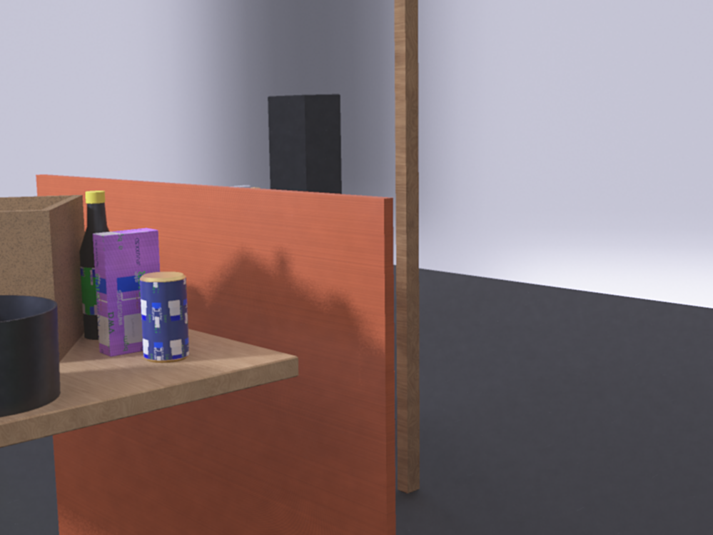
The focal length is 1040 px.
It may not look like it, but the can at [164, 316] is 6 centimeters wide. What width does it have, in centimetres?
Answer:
6 centimeters.
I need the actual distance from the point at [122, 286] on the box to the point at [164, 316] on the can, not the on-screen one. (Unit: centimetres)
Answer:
9 centimeters.
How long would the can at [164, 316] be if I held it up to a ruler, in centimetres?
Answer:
12 centimeters.
